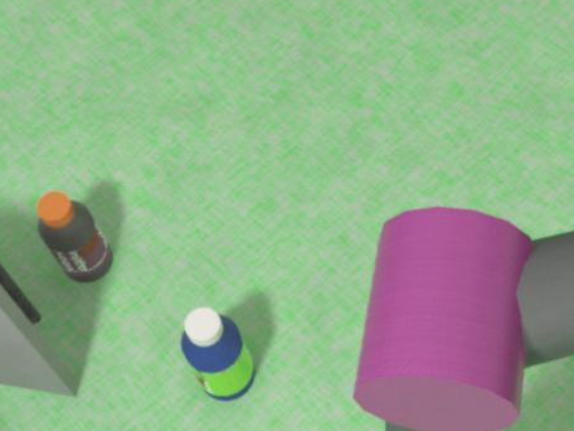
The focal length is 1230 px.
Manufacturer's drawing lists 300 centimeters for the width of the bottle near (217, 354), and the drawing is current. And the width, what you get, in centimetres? Roughly 5.1 centimeters. The 300 centimeters figure must have the wrong number or unit.
